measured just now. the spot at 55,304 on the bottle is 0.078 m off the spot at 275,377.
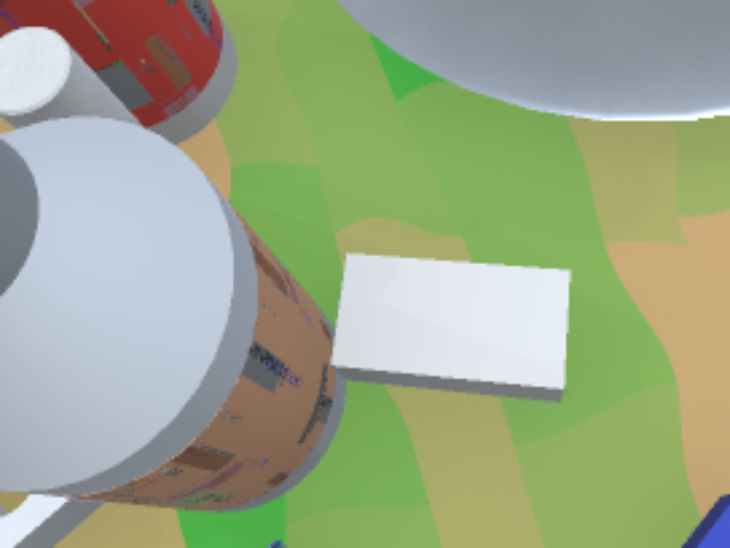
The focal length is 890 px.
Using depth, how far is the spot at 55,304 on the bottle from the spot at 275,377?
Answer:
0.078 m
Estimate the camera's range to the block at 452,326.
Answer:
Approximately 0.29 m
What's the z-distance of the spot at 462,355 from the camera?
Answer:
Approximately 0.287 m
